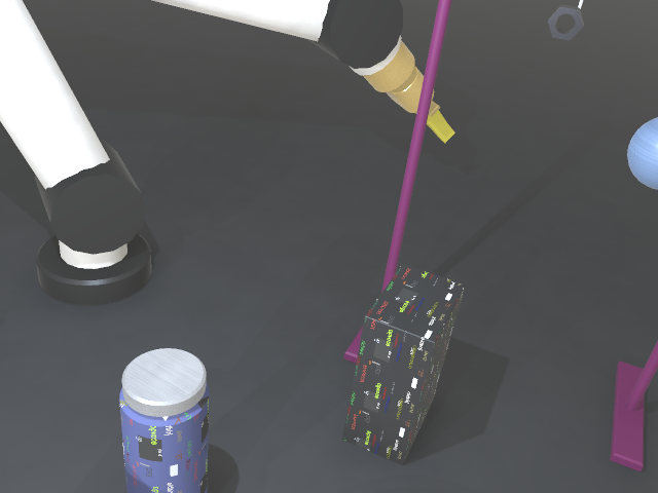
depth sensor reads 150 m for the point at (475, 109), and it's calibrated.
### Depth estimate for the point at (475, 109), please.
I think there's been a mix-up: it looks like 151.9 centimeters, not 150 m.

